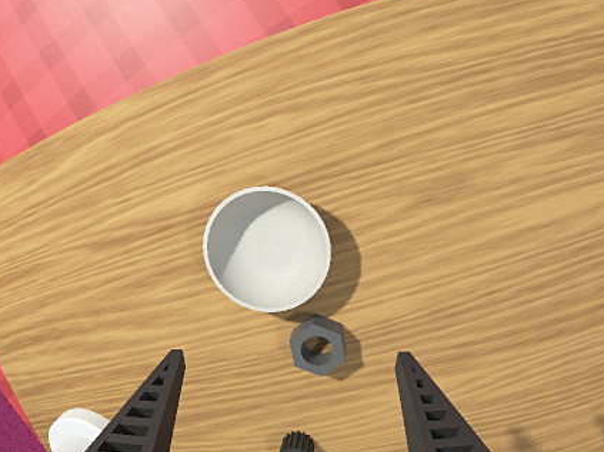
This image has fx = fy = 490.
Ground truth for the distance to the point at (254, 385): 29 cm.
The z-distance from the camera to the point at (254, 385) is 29 cm.
